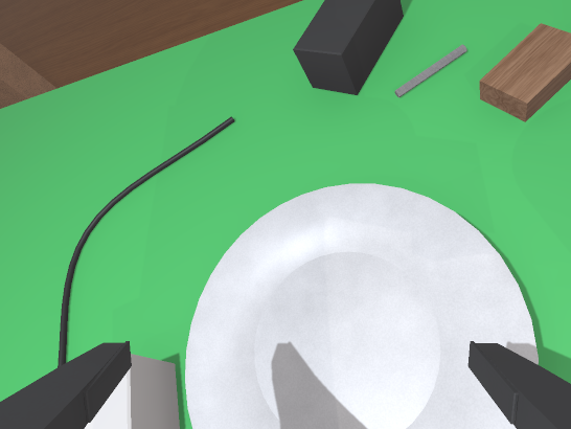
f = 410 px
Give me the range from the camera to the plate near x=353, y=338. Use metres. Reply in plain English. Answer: Estimated at 0.201 metres.
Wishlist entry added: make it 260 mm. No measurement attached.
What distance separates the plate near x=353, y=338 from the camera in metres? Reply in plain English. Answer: I'd estimate 0.201 metres.
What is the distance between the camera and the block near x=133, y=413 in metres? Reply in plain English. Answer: About 0.197 metres.
